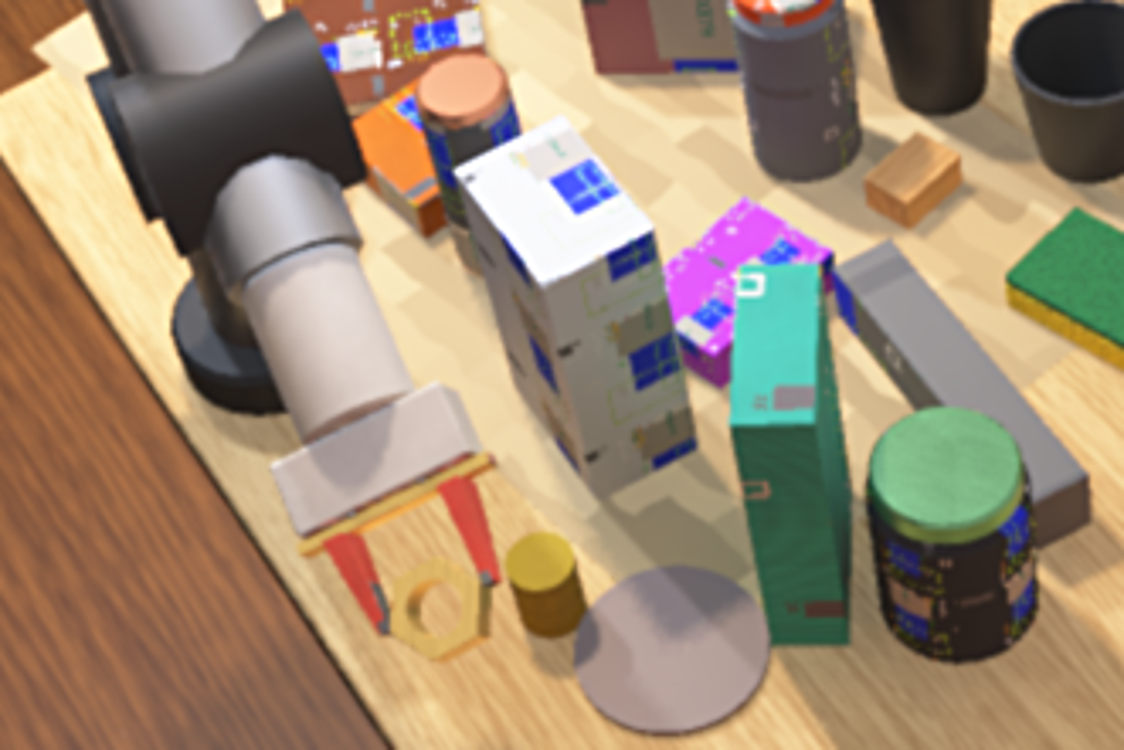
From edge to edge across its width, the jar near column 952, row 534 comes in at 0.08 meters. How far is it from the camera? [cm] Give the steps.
Actual size = 8.0 cm (your figure)
Edges: (871, 542), (1034, 529)
Size in pixels = √((1034 - 871)² + (542 - 529)²) = 164 px
Focal length ≈ 2900 px
Distance from the camera = focal length × actual size / size in pixels = 2900 × 8.0 / 164 = 141.5 cm
